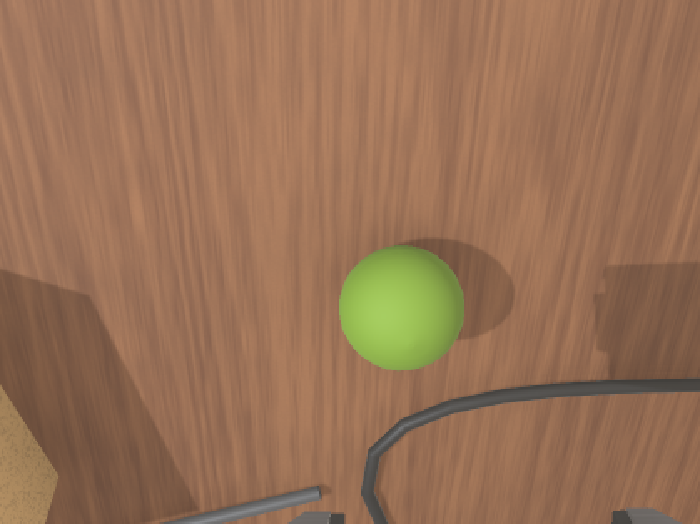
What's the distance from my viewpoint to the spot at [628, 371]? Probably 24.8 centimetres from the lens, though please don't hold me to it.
Close to 29.6 centimetres.
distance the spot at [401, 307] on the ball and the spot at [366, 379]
About 6.7 centimetres.
